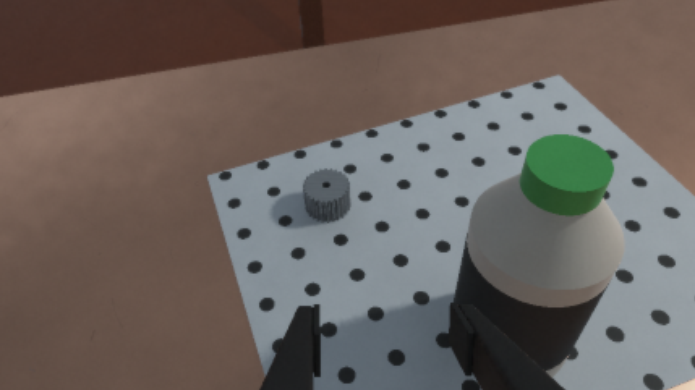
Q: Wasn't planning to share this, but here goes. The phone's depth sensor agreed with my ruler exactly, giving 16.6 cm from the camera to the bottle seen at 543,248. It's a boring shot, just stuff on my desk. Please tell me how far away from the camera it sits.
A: The depth is 16.6 cm.
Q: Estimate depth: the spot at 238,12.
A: The camera is 156.4 cm from the spot at 238,12.
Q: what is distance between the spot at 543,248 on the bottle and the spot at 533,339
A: It comes to 4 cm.
